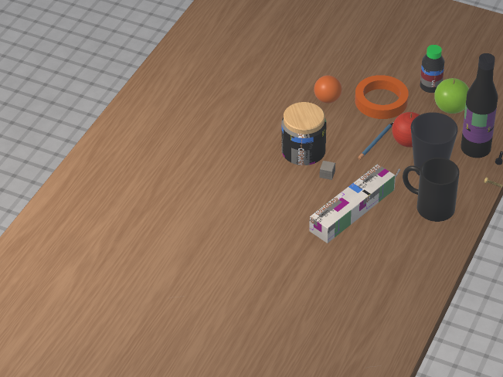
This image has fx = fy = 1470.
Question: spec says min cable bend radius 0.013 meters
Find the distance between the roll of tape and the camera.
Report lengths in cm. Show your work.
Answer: Actual size ≈ 10.5 cm
Edge pixels: (355, 96), (407, 96)
Apparent size = 407 - 355 = 52 px
Distance from the camera = focal length · actual size / apparent size = 1470 · 10.5 / 52 = 296.8 cm
